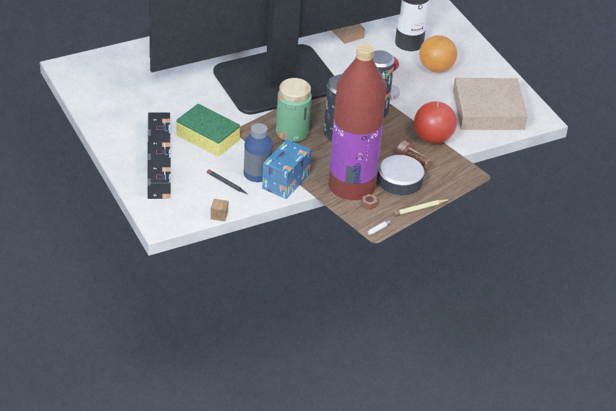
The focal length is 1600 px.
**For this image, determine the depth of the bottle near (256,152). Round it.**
Around 2.9 metres.

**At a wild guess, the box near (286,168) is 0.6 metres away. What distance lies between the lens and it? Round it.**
Around 2.9 metres.

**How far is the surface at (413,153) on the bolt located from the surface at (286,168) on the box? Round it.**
Around 0.3 metres.

